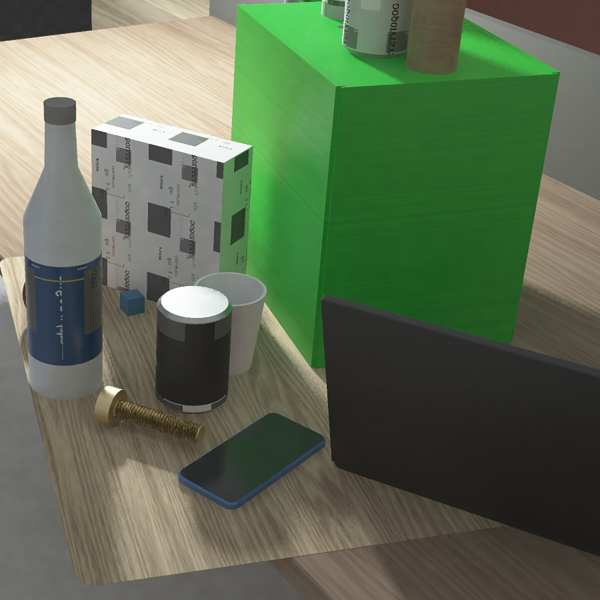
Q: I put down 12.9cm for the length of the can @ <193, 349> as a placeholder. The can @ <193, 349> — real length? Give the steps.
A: Distance ≈ 120.2 cm
Endpoints: (192, 413), (195, 286)
Span in the image = √((195 − 192)² + (413 − 286)²) = 127 px
Focal length ≈ 1210 px
Real span = distance × span in the image ÷ focal length = 120.2 × 127 ÷ 1210 = 12.6 cm
